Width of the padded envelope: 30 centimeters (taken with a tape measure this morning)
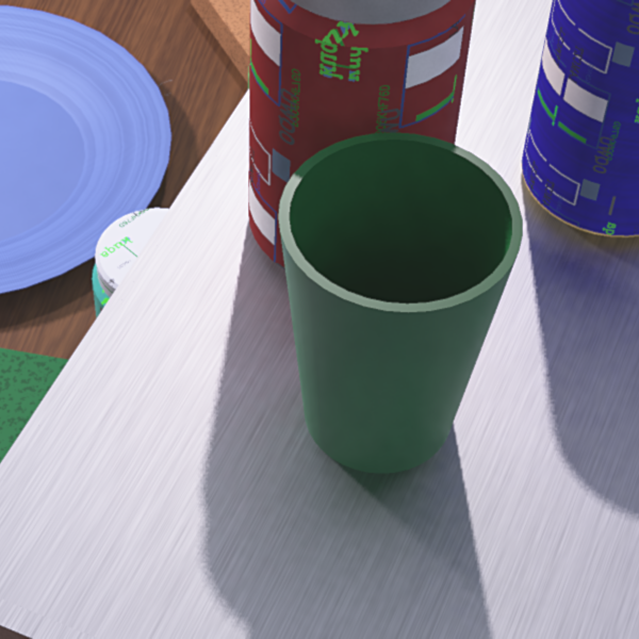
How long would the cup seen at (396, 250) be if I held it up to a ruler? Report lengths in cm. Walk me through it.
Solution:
Distance ≈ 50.1 cm
Endpoints: (316, 442), (433, 137)
Span in pixels = √((433 − 316)² + (442 − 137)²) = 327 px
Focal length ≈ 1610 px
Actual span = distance × span in pixels ÷ focal length = 50.1 × 327 ÷ 1610 = 10.2 cm
